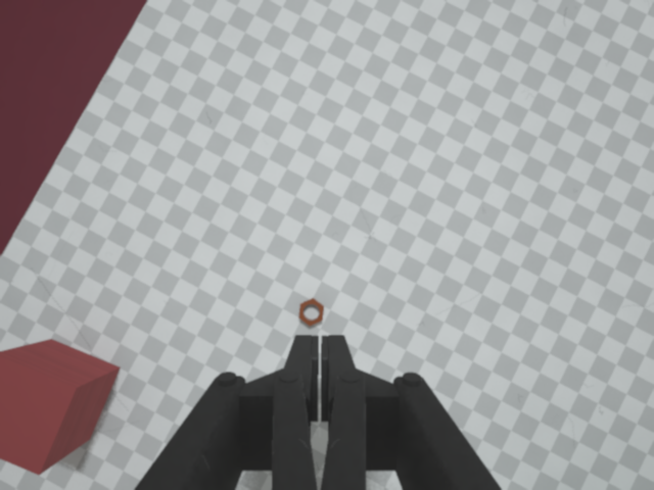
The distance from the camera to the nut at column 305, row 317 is 23 cm.
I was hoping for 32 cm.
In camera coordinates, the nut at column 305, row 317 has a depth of 23 cm.
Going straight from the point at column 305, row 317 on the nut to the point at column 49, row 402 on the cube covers 12.2 cm.
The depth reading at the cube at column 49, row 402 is 19.4 cm.
